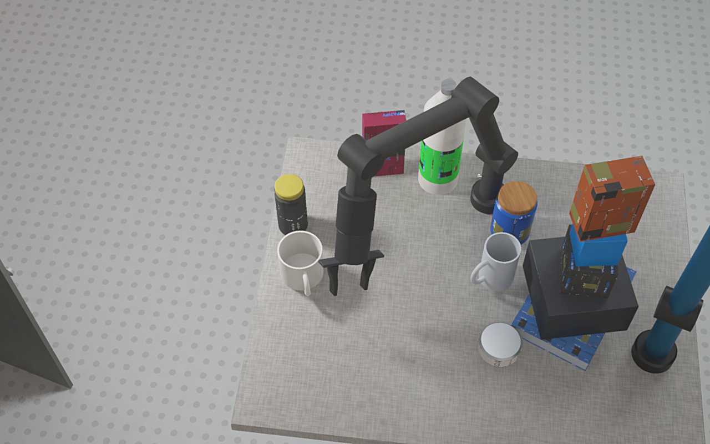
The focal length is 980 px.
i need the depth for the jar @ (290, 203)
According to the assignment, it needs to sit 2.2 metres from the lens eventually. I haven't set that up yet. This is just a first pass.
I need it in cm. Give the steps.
True size ≈ 6.2 cm
Edges: (275, 205), (306, 202)
Apparent size = √((306 - 275)² + (205 - 202)²) = 31 px
Depth = focal length × true size / apparent size = 980 × 6.2 / 31 = 196.0 cm
